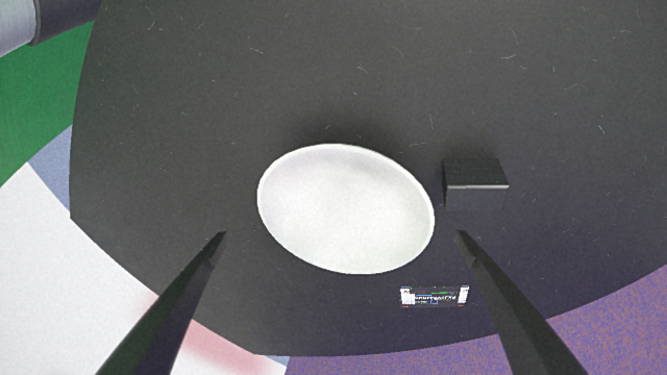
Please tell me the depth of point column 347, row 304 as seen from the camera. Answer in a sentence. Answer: Point column 347, row 304 has a depth from the camera of 37.2 cm.
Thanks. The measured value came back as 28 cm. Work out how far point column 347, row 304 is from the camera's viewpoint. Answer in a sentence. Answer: Relative to the camera, point column 347, row 304 sits at a depth of 28 cm.
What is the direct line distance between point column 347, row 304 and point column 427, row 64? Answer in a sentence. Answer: The direct distance between point column 347, row 304 and point column 427, row 64 works out to 24.4 cm.
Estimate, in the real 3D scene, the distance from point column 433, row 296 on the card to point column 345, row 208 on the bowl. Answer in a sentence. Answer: Taking depth into account, point column 433, row 296 on the card and point column 345, row 208 on the bowl are 13.2 cm apart.
